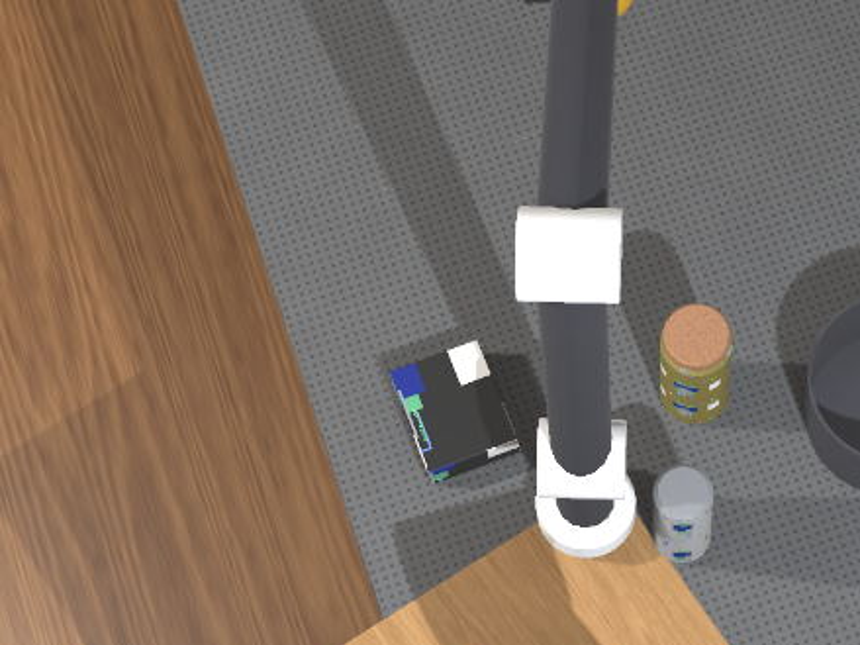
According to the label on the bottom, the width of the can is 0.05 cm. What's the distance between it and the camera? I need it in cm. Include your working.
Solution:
0.05 cm can't be right, so I'll go by the picture.
Physical span ≈ 5.0 cm
Edge pixels: (653, 513), (710, 513)
Span in the image = 710 - 653 = 57 px
Focal length ≈ 2540 px
Distance from the camera = focal length × physical span / span in the image = 2540 × 5.0 / 57 = 222.8 cm
